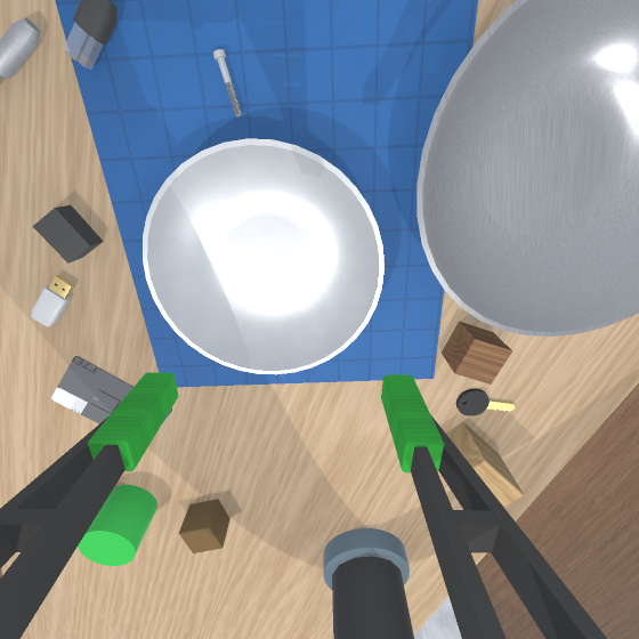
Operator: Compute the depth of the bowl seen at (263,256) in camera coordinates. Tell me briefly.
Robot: Approximately 22.8 cm.
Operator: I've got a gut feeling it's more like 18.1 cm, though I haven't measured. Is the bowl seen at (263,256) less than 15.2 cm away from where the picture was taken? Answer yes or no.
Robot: no
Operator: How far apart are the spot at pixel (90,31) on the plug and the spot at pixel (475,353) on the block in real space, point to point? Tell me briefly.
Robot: About 28.6 cm, straight-line.
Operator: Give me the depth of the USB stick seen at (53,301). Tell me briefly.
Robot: Looks like 24.1 cm.
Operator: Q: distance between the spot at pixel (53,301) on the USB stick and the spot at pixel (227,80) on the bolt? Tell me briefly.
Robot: Roughly 19 cm.
